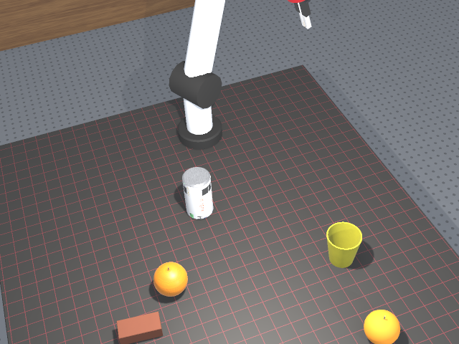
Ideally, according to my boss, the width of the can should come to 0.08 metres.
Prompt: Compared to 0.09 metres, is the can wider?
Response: no

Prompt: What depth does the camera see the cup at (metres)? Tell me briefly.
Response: It's roughly 1.38 metres from the lens.

